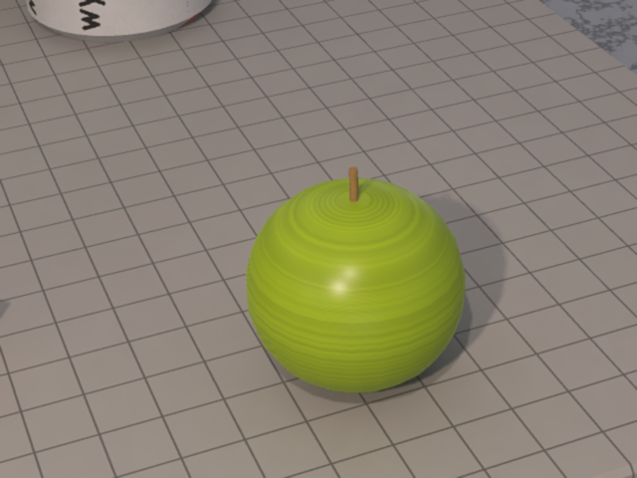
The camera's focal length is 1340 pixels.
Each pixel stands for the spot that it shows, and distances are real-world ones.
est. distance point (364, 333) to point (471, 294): 83 mm
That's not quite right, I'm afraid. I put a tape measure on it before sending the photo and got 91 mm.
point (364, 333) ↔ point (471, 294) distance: 91 mm
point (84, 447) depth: 422 mm
